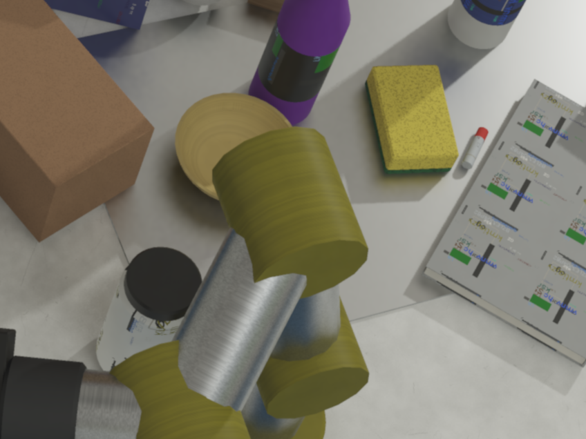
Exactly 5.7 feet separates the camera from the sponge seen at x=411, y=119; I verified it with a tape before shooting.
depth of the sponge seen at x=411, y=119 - 5.7 feet
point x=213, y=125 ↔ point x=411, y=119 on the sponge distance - 0.5 feet
